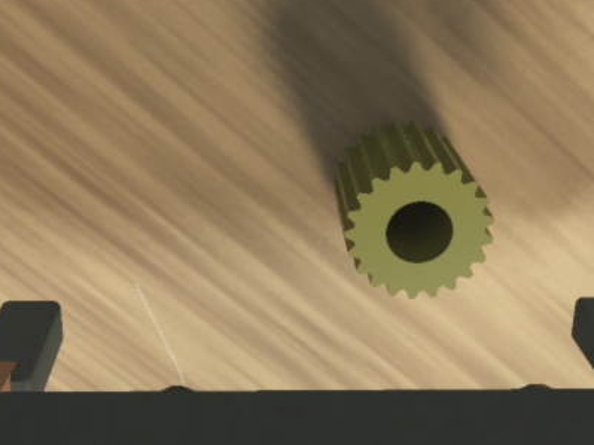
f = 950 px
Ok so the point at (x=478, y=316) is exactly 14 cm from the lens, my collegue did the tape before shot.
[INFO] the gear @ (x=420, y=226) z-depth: 12.6 cm
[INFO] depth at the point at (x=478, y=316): 14 cm
